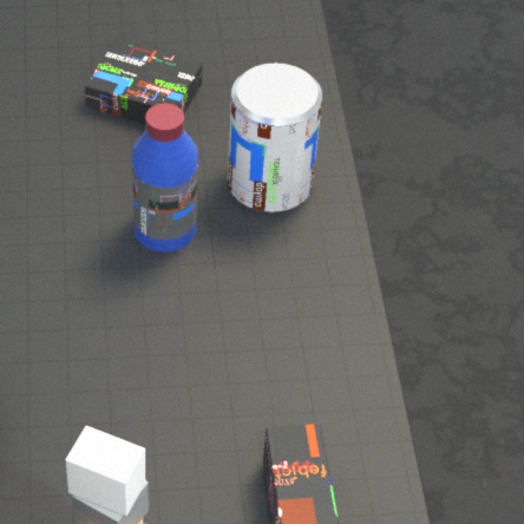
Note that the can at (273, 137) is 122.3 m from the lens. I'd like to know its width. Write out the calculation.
122.3 m can't be right, so I'll go by the picture.
Distance from the camera ≈ 122.3 cm
Opposite edges: (229, 135), (317, 140)
Size in the image = sqrt((317 - 229)^2 + (140 - 135)^2) = 88 px
Focal length ≈ 1480 px
Real size = distance from the camera * size in the image / focal length = 122.3 * 88 / 1480 = 7.3 cm
